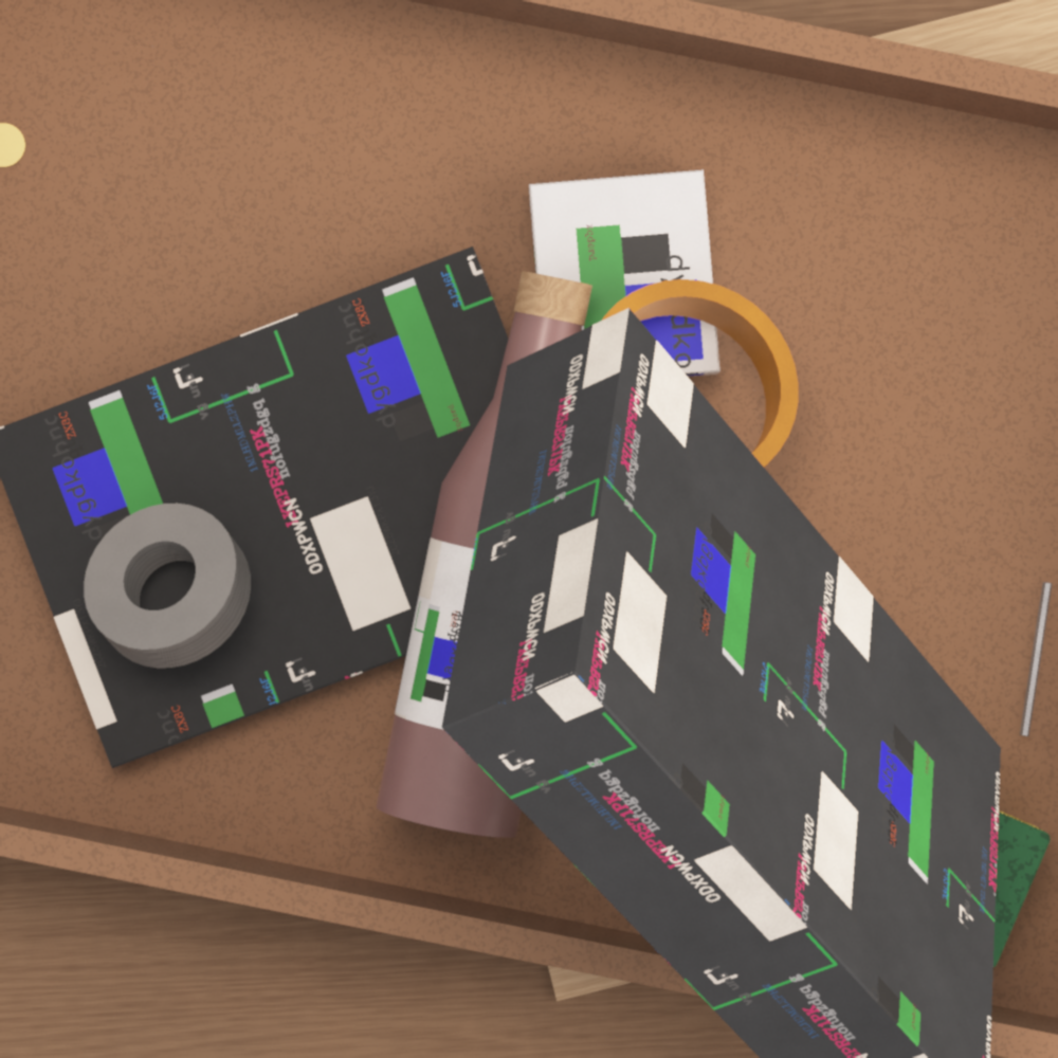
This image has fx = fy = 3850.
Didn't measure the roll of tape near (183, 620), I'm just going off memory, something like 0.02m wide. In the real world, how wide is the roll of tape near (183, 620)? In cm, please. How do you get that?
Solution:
Depth: about 159.9 cm
Opposite edges: (103, 633), (231, 537)
Apparent size = sqrt((231 - 103)^2 + (633 - 537)^2) = 160 px
True size = depth * apparent size / focal length = 159.9 * 160 / 3850 = 6.6 cm
